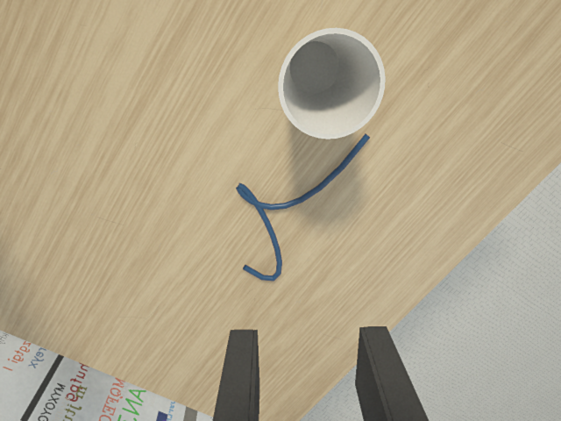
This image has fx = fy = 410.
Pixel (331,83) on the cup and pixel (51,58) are 224 mm apart.
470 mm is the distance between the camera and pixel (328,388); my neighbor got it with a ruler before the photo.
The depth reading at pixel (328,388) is 470 mm.
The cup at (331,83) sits 318 mm from the camera.
